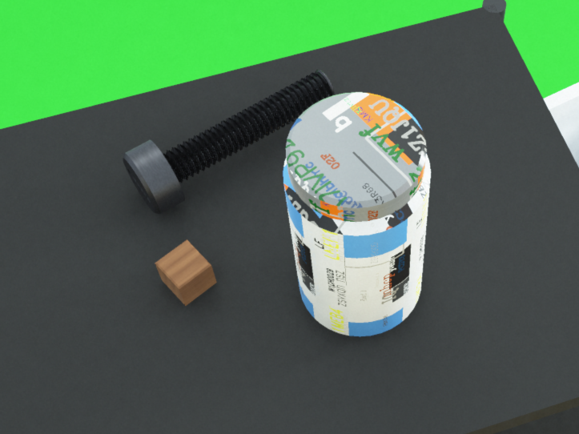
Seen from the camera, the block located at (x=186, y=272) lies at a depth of 0.511 m.
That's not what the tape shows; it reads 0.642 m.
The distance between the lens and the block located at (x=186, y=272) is 0.642 m.
